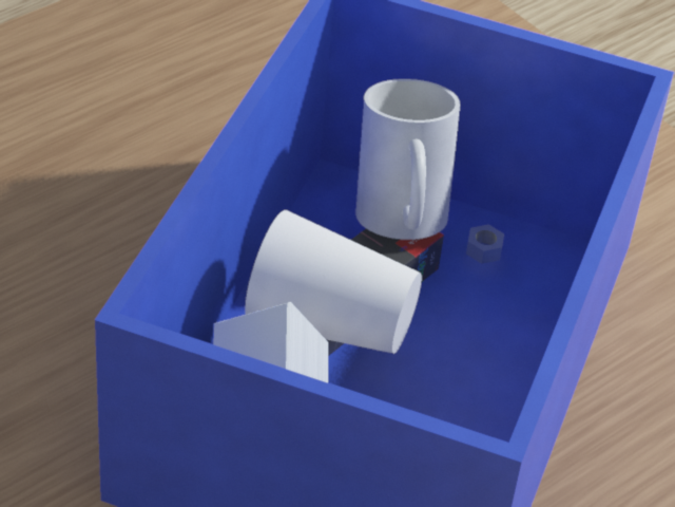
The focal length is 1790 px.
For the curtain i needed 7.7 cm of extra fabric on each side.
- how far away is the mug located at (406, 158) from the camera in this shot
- approximately 124.7 cm
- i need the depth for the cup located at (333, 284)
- approximately 116.6 cm
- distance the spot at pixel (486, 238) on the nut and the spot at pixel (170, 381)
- approximately 37.4 cm
